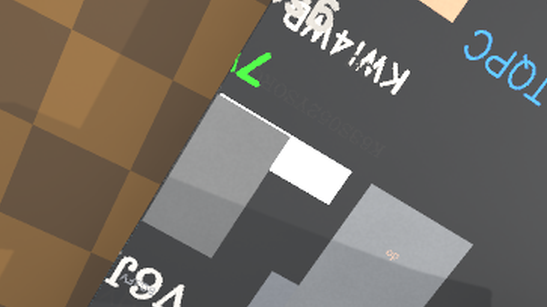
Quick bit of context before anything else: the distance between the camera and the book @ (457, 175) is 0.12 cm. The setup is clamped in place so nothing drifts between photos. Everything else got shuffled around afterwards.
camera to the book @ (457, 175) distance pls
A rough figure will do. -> That 0.12 cm doesn't fit this picture. I'd estimate 0.12 m.
